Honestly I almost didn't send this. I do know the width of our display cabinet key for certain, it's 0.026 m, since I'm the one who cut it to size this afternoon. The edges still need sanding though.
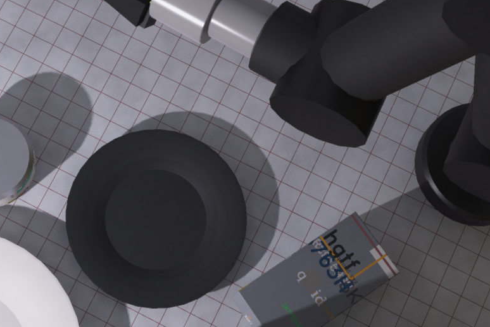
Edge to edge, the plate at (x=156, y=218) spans 0.172 m.
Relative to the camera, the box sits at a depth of 1.025 m.
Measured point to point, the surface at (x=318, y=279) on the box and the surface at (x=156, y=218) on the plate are 0.167 m apart.
